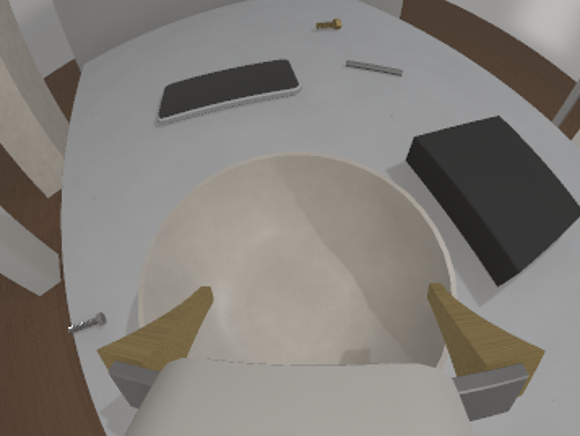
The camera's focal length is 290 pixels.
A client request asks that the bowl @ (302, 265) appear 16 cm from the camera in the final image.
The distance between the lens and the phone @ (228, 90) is 26.7 cm.
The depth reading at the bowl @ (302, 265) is 17 cm.
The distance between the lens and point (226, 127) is 24.8 cm.
